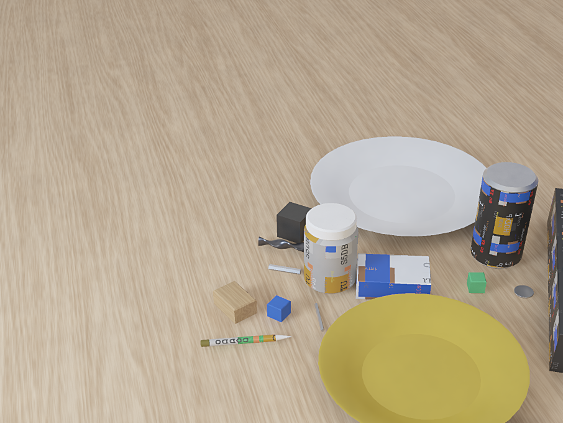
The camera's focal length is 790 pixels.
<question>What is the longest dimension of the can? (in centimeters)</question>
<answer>13.2 cm</answer>
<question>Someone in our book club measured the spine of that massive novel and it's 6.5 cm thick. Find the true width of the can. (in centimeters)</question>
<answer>6.4 cm</answer>
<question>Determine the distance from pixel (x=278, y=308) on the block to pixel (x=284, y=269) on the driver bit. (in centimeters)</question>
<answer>9.4 cm</answer>
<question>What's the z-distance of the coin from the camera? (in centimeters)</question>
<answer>96.7 cm</answer>
